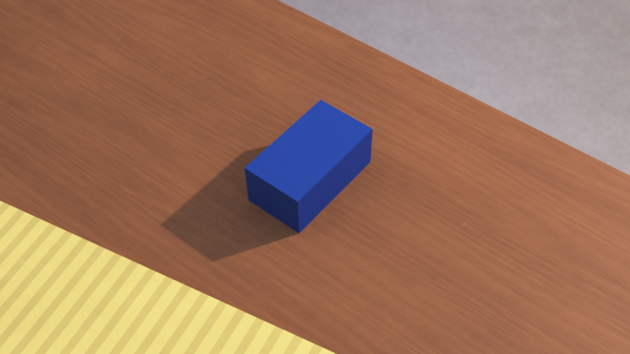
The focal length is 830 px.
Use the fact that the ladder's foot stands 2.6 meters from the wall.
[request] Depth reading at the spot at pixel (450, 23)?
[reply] About 1.605 meters
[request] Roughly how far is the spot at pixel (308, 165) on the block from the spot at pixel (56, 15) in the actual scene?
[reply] About 0.212 meters
